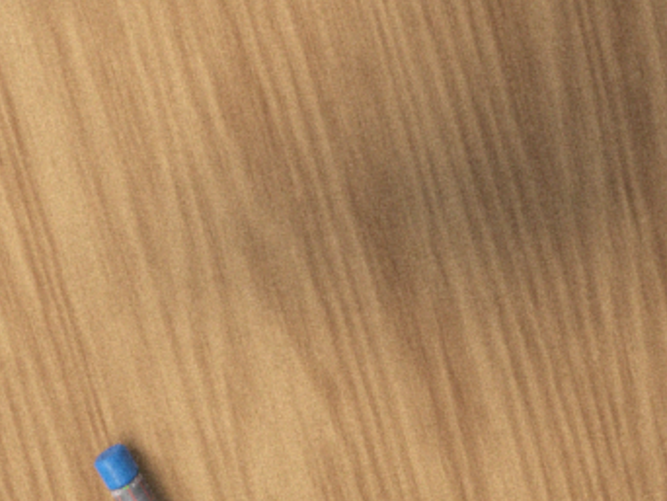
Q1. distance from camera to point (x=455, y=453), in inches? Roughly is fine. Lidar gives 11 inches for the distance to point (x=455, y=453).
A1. 11 inches

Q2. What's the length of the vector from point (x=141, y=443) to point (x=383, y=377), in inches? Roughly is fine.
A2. 3 inches

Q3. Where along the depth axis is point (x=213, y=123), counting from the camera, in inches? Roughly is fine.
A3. 10 inches

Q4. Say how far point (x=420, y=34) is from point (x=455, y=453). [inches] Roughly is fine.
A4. 6 inches

